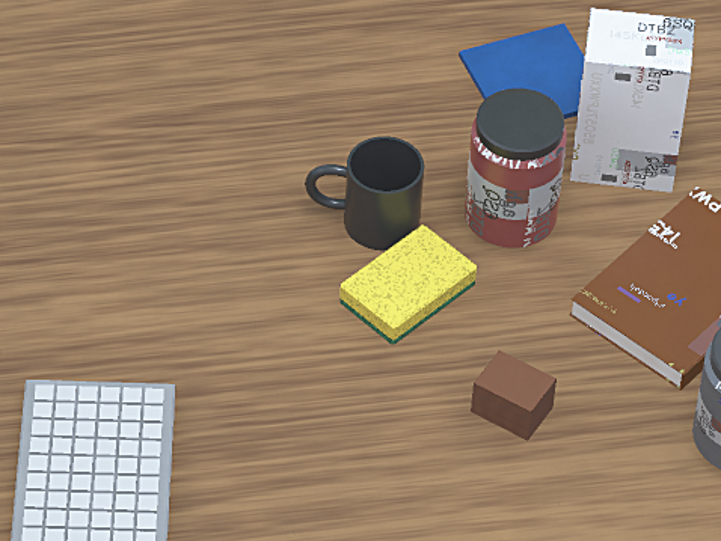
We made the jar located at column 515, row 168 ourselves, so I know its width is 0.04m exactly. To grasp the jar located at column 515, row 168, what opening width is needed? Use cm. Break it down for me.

Real size = 4.0 cm (as stated)
Answer: 4.0 cm
